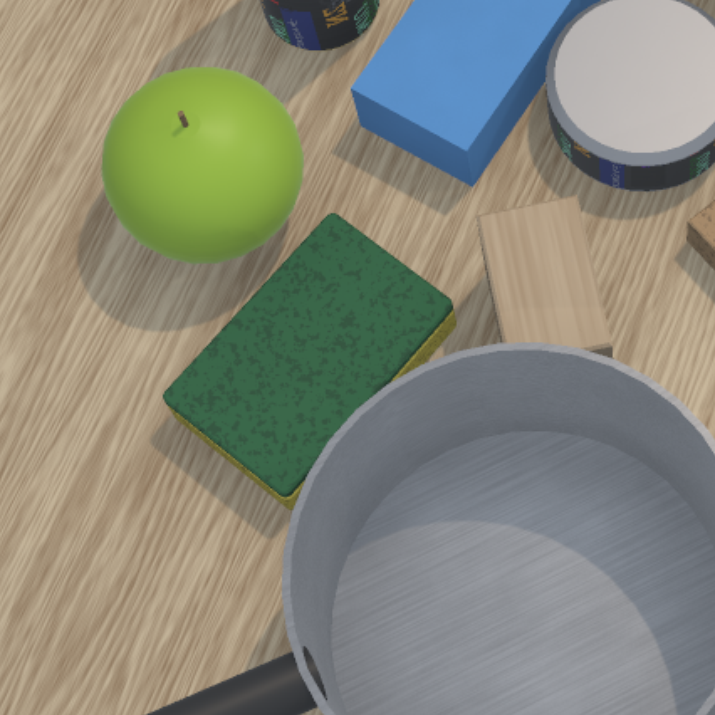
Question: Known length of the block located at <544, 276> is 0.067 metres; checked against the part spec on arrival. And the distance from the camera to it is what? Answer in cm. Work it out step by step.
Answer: True size = 6.7 cm (from the question)
Edge pixels: (527, 204), (556, 342)
Apparent size = √((556 - 527)² + (342 - 204)²) = 141 px
Focal length ≈ 2070 px
Depth = focal length · true size / apparent size = 2070 · 6.7 / 141 = 98.4 cm
